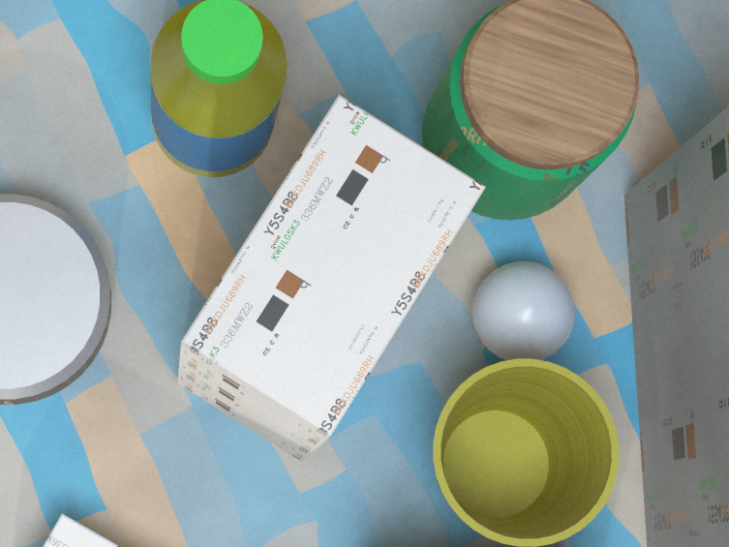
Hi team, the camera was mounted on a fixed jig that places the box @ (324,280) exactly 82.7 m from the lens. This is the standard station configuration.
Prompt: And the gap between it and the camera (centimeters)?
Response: It looks closer to 82.7 cm, so I'd double-check that 82.7 m.

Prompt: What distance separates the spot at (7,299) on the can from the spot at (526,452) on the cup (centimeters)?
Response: 22.8 cm

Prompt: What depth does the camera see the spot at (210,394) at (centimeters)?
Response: 94.4 cm

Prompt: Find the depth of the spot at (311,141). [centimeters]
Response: 83.3 cm

